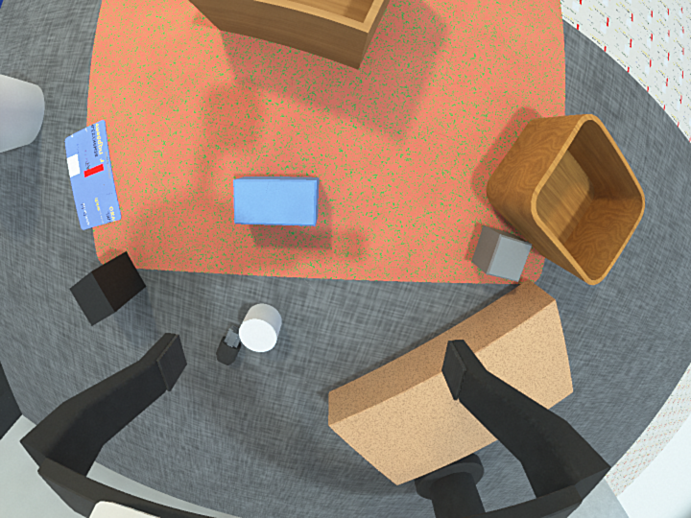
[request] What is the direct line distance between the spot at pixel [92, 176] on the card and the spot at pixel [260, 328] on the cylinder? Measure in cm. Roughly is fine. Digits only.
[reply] 19
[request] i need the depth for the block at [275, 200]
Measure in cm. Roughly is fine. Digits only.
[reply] 19
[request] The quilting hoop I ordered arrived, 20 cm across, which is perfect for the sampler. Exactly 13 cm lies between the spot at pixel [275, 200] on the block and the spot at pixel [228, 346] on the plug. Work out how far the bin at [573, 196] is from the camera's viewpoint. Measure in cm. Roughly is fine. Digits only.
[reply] 22
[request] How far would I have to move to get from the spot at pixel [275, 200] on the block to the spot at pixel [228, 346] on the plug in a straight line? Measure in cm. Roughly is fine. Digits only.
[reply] 13
